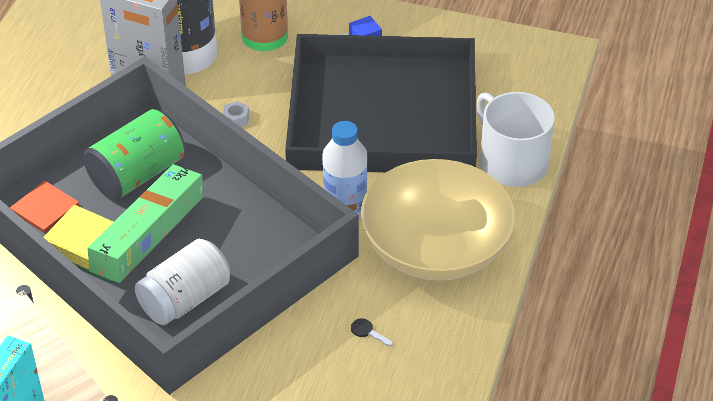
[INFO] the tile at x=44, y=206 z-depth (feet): 6.6
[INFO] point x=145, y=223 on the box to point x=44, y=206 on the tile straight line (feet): 0.6
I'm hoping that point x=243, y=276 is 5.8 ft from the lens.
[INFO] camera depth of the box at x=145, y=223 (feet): 6.2
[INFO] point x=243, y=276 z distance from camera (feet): 6.3
